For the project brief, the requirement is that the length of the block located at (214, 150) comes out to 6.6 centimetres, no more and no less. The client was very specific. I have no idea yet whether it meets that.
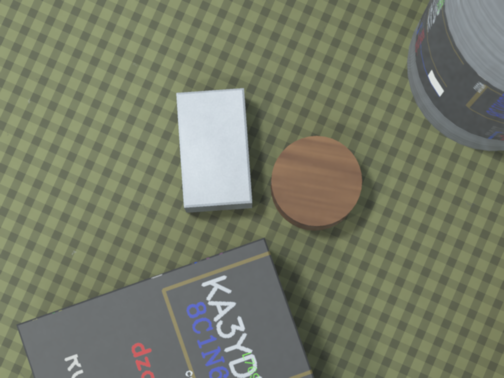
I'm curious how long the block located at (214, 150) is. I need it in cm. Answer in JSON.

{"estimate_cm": 6}

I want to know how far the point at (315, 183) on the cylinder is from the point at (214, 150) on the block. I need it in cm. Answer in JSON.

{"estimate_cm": 5.2}

